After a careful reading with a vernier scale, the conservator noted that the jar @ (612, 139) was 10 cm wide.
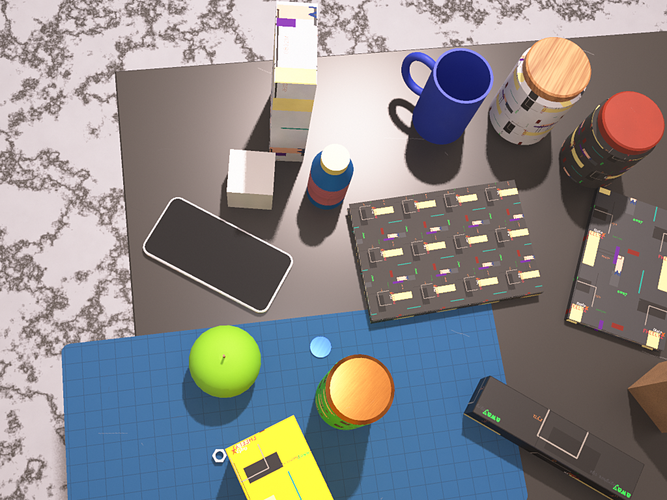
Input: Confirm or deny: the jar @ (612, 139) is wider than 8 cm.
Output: yes
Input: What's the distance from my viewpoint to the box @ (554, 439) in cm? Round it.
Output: 107
